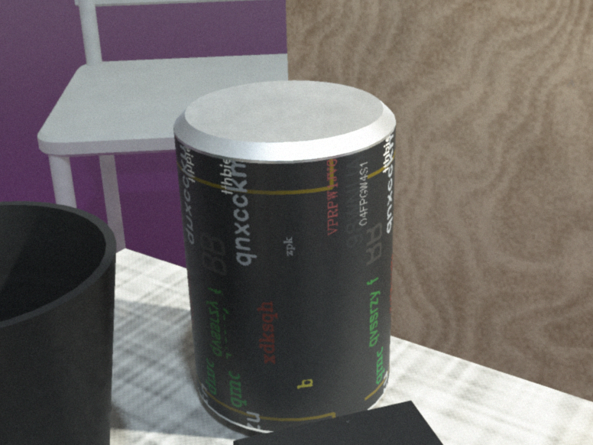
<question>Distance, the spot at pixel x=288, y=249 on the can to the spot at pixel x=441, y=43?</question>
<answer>Approximately 10 inches</answer>
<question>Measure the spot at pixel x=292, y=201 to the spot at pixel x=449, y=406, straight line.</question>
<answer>Approximately 4.3 inches</answer>
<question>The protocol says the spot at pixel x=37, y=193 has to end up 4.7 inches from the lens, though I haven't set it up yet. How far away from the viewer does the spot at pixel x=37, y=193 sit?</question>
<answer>Approximately 86.3 inches</answer>
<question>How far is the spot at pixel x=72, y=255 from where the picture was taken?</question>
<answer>Approximately 10.9 inches</answer>
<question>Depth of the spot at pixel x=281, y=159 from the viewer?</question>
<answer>Approximately 10 inches</answer>
